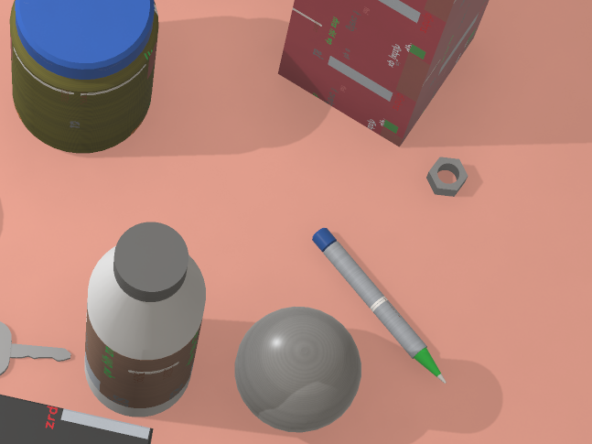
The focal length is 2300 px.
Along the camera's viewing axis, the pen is 106.7 centimetres out.
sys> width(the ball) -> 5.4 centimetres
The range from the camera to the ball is 99.1 centimetres.
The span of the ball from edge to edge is 5.4 centimetres.
